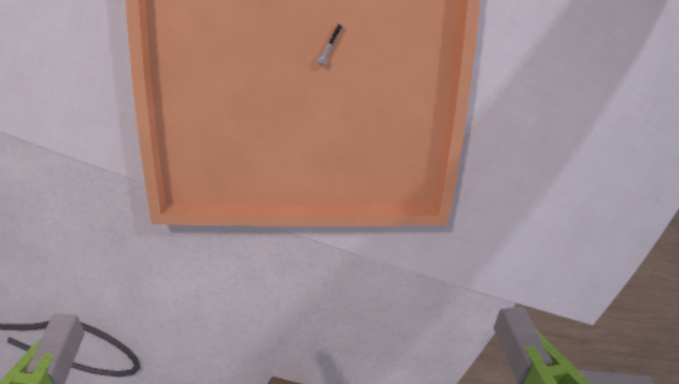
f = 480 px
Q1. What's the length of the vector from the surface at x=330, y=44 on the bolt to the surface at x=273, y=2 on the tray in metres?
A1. It's about 0.034 m.

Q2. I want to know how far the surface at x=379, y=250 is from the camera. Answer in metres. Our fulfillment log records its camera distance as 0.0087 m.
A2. 0.0087 m can't be right. It looks like about 0.29 m.

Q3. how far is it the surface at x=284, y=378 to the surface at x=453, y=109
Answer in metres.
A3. Around 0.234 m, point to point.

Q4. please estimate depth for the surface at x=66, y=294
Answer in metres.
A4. Maybe 0.288 m.

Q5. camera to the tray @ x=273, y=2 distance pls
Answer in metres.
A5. About 0.213 m.

